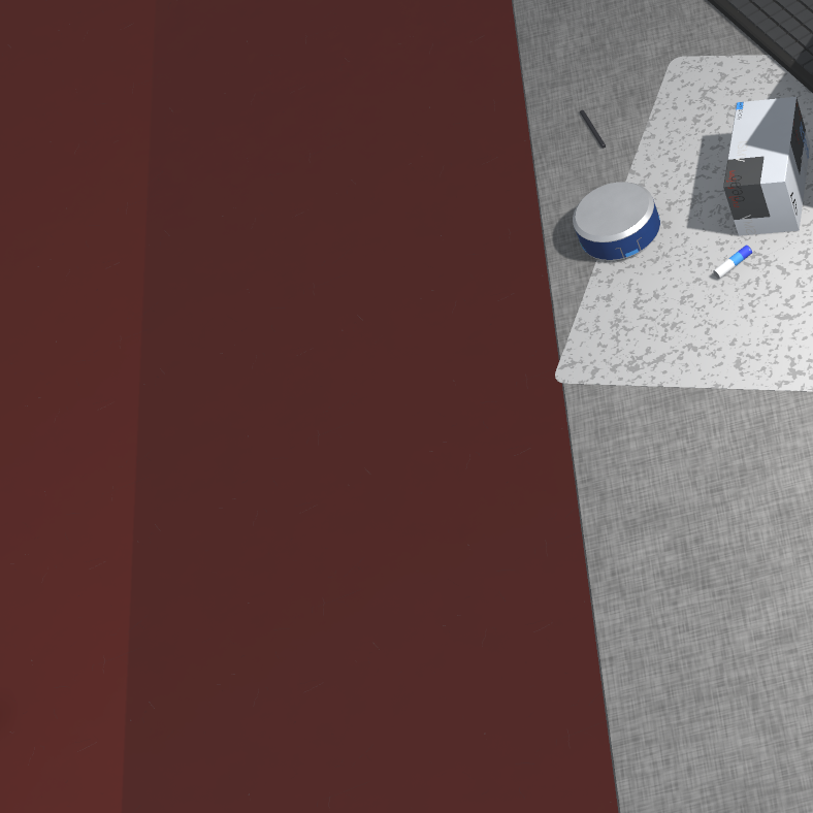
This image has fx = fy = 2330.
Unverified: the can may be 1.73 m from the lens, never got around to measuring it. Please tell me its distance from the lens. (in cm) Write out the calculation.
True size ≈ 8.3 cm
Edges: (578, 235), (655, 206)
Size in pixels = sqrt((655 - 578)^2 + (235 - 206)^2) = 82 px
Distance from the camera = focal length * true size / size in pixels = 2330 * 8.3 / 82 = 235.8 cm
